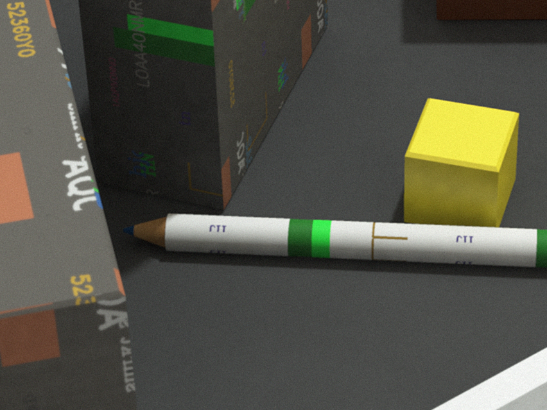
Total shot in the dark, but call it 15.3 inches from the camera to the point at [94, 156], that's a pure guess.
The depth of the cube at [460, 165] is 18.8 inches.
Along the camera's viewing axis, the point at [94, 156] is 20.2 inches out.
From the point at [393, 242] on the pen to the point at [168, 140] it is 2.2 inches.
